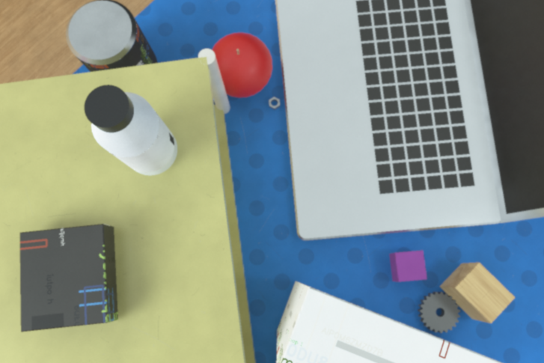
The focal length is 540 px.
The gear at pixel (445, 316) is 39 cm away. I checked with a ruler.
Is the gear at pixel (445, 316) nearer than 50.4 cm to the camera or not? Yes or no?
yes
